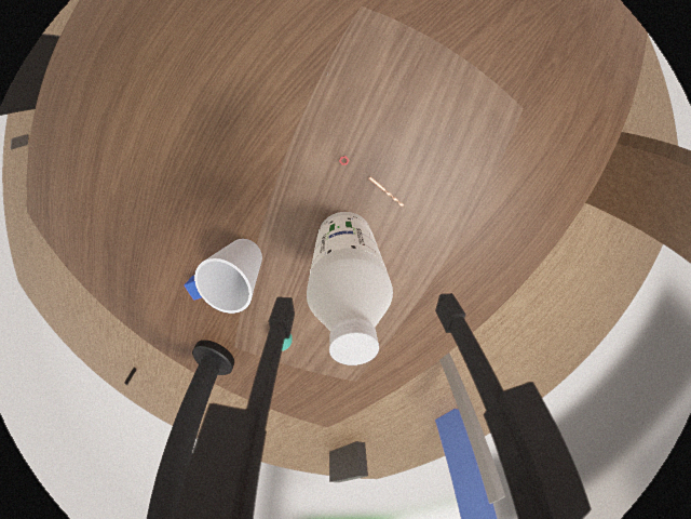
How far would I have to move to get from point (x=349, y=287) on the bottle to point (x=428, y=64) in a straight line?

I'd say 268 mm.

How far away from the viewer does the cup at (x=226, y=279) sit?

Its depth is about 279 mm.

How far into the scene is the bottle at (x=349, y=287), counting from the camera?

Roughly 157 mm.

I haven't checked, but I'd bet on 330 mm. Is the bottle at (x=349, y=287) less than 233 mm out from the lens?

yes

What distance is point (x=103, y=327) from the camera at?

Point (x=103, y=327) sits about 1402 mm away.

